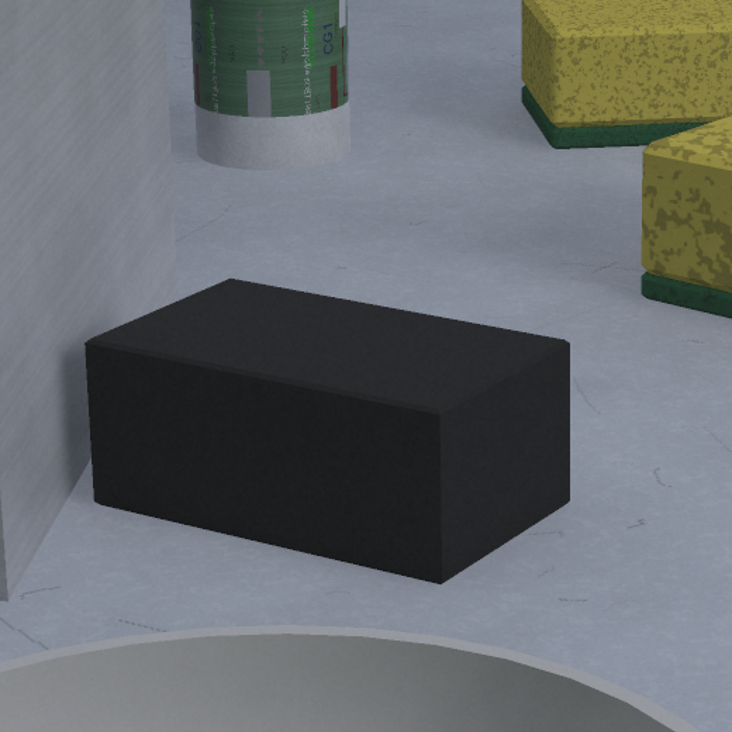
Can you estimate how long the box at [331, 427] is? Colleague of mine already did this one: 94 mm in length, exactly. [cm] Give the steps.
Actual size = 9.4 cm, as given
There's nothing to calculate: the length is 9.4 cm.
